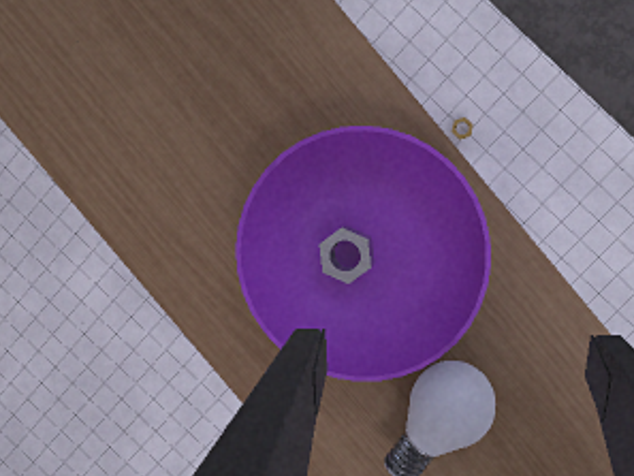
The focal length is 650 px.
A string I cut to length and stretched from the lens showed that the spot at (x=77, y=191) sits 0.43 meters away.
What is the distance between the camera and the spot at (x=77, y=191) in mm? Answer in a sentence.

It's 430 millimetres away.

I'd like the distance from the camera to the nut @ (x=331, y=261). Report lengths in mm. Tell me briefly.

381 millimetres from the camera.

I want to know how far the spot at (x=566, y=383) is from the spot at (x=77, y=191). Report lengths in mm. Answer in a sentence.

It comes to 321 millimetres.

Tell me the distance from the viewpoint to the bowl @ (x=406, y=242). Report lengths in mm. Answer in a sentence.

It's 382 millimetres away.

